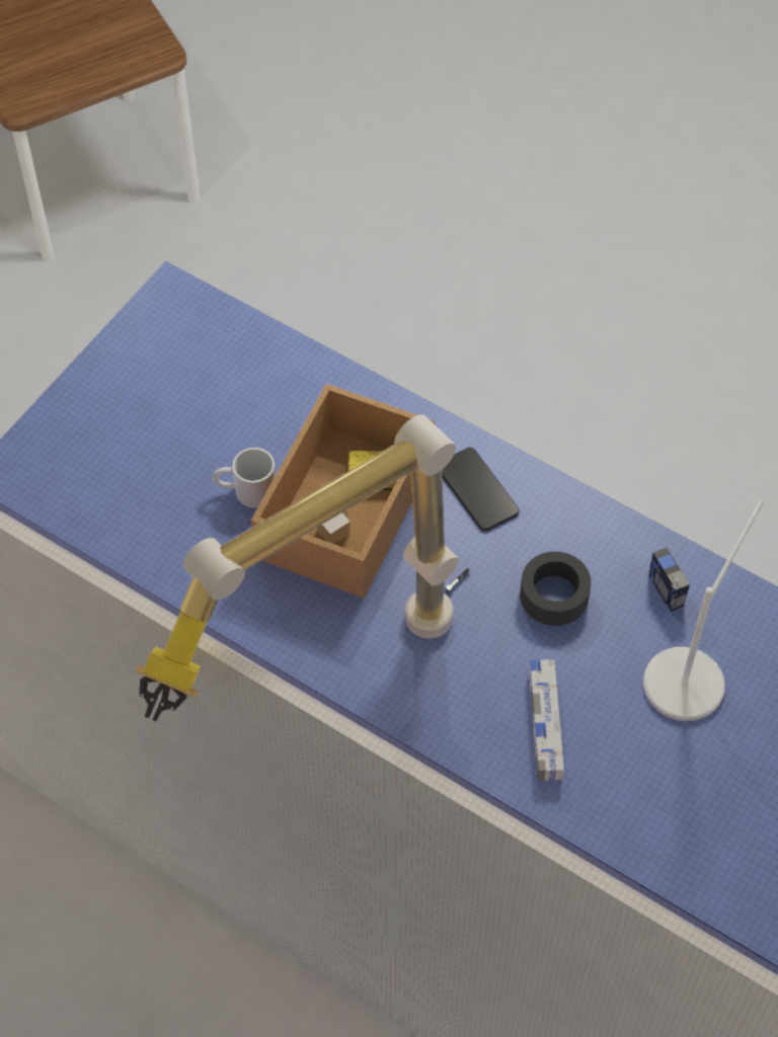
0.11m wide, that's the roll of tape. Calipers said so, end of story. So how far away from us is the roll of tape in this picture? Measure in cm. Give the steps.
True size = 11.0 cm (your figure)
Endpoints: (520, 582), (588, 594)
Size in the image = √((588 - 520)² + (594 - 582)²) = 69 px
Focal length ≈ 1940 px
Distance = focal length × true size / size in the image = 1940 × 11.0 / 69 = 309.3 cm
